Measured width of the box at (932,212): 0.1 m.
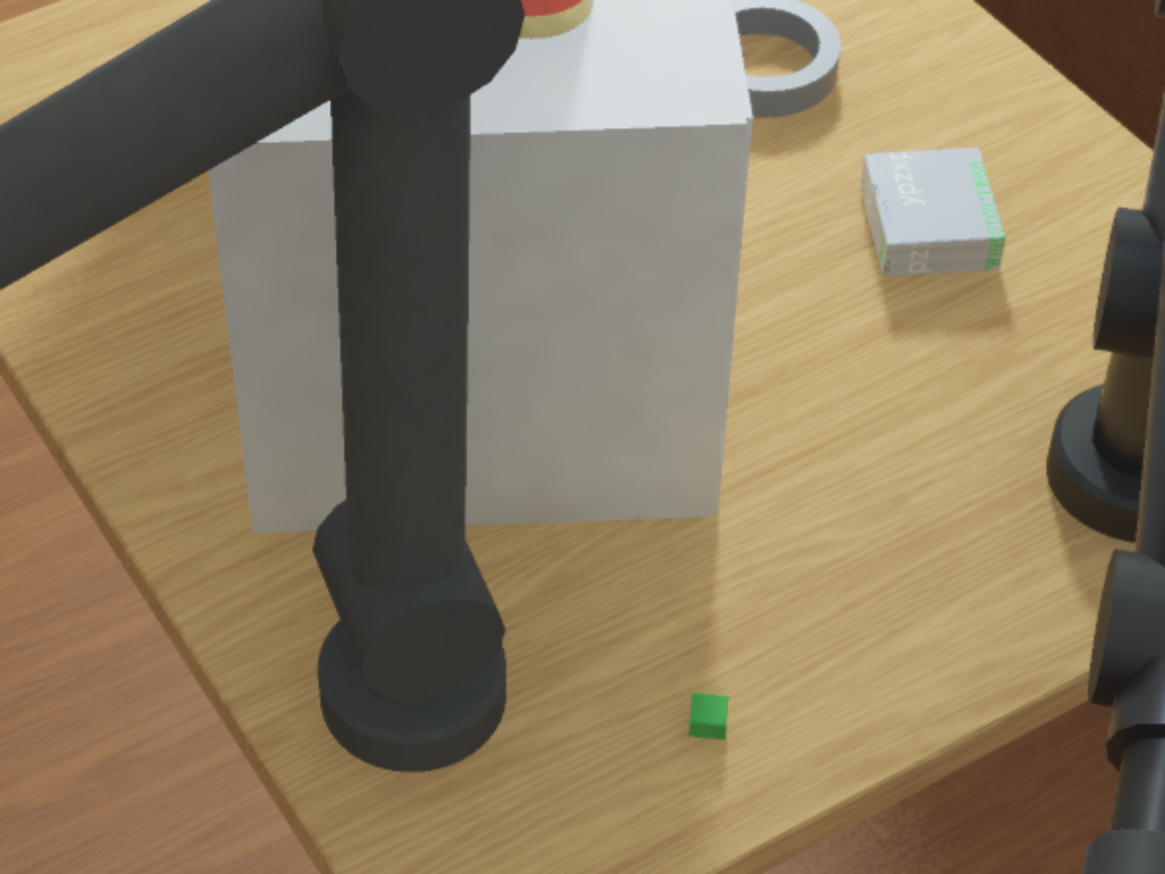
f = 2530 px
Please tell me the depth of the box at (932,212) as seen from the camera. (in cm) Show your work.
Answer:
Actual span = 10.0 cm (your figure)
Edge pixels: (868, 215), (995, 208)
Span in pixels = sqrt((995 - 868)^2 + (215 - 208)^2) = 127 px
Distance from the camera = focal length * actual span / span in pixels = 2530 * 10.0 / 127 = 199.2 cm
